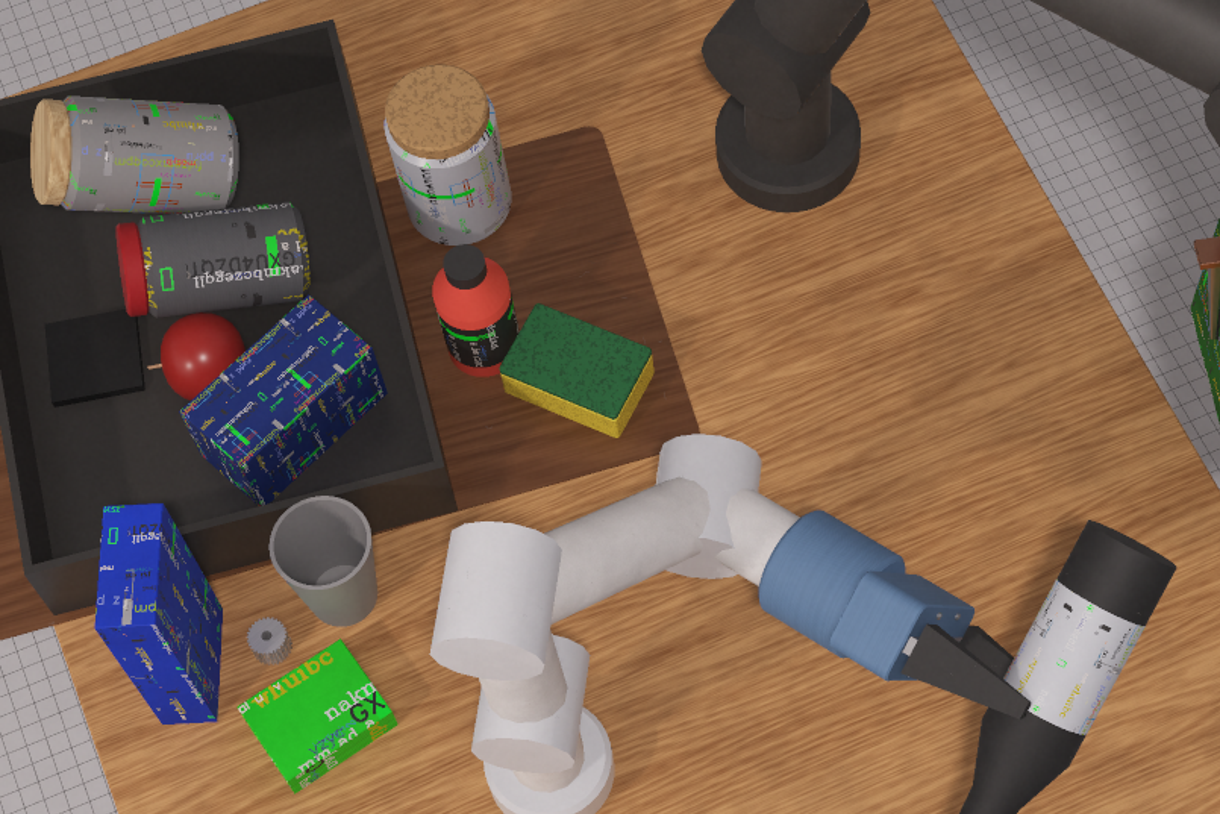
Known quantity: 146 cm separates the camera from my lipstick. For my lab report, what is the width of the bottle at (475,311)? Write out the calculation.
Depth: about 179.4 cm
Endpoints: (440, 319), (510, 301)
Size in the image = sqrt((510 - 440)^2 + (319 - 301)^2) = 72 px
Focal length: about 2480 px
True size = depth * size in the image / focal length = 179.4 * 72 / 2480 = 5.2 cm
